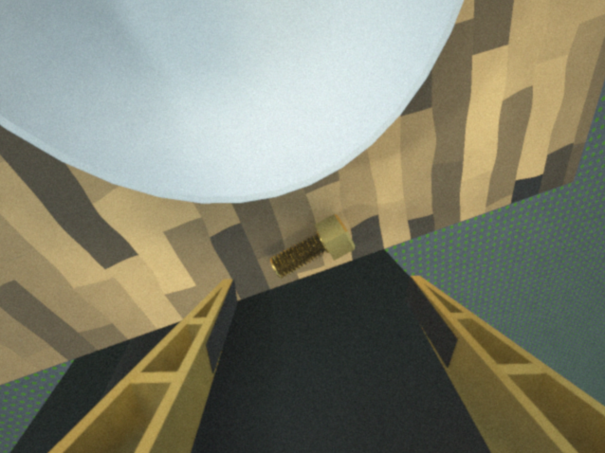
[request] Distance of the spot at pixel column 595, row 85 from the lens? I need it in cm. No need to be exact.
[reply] 15
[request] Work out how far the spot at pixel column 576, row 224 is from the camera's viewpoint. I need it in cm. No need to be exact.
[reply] 137
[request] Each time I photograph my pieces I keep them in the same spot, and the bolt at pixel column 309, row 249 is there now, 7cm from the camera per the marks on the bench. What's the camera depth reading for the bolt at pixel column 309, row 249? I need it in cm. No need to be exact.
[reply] 7
